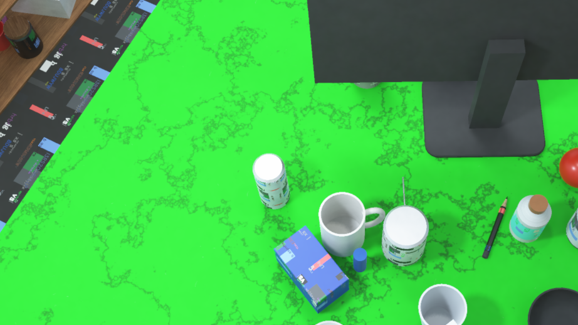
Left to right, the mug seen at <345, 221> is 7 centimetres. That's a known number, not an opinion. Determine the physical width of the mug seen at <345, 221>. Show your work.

Real span = 7.0 cm, as given
Answer: 7.0 cm
